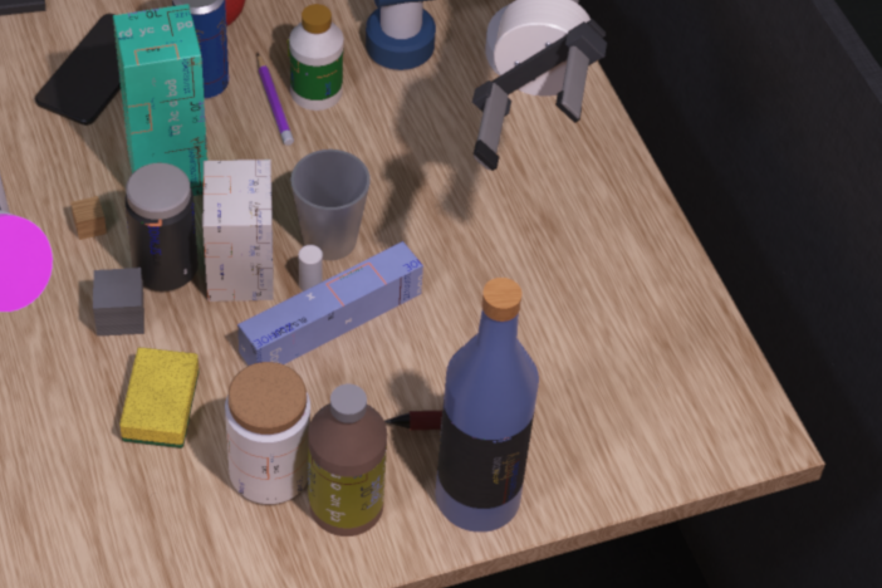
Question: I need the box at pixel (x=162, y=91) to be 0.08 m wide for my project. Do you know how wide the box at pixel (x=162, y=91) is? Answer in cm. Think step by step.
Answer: Distance ≈ 189.6 cm
Opposite edges: (124, 107), (203, 98)
Size in pixels = √((203 − 124)² + (107 − 98)²) = 80 px
Focal length ≈ 2010 px
Actual size = distance × size in pixels ÷ focal length = 189.6 × 80 ÷ 2010 = 7.5 cm
